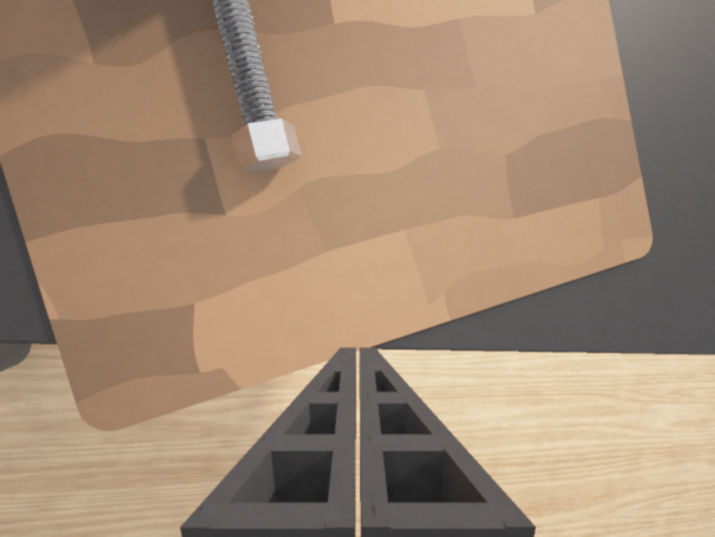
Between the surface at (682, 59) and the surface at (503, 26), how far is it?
Estimated: 14.6 cm.
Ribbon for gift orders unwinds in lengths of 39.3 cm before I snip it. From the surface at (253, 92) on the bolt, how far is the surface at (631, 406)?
Close to 146.5 cm.
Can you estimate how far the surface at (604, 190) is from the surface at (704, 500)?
About 166.2 cm apart.
